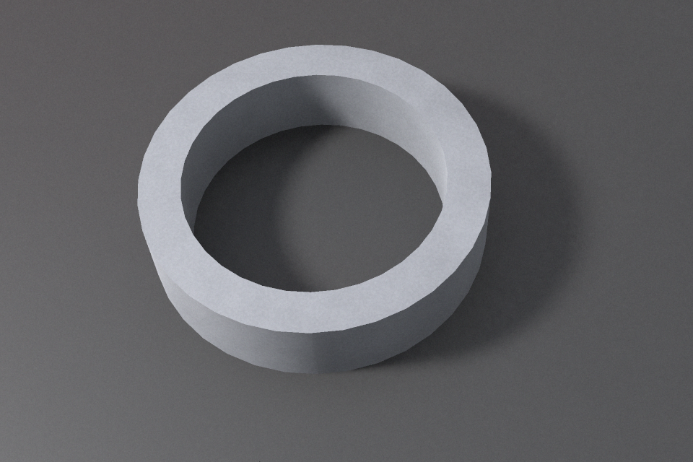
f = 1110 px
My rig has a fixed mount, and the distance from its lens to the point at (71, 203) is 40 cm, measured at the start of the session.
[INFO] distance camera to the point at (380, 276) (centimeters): 34
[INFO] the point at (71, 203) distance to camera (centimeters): 40
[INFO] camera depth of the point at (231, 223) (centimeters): 39
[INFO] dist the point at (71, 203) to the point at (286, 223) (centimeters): 8
